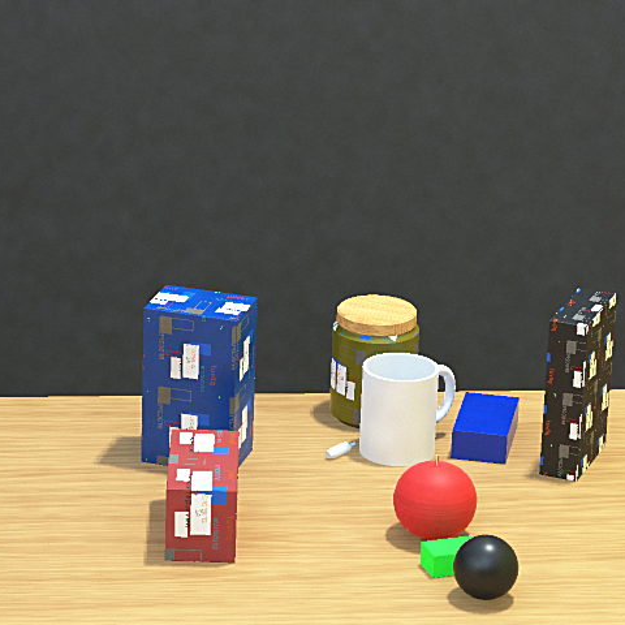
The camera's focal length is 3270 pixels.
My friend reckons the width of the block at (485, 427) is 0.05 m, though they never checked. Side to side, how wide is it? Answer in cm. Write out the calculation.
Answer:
Distance from the camera ≈ 314.8 cm
Edge pixels: (455, 424), (515, 431)
Size in the image = √((515 - 455)² + (431 - 424)²) = 60 px
Actual size = distance from the camera · size in the image / focal length = 314.8 · 60 / 3270 = 5.8 cm
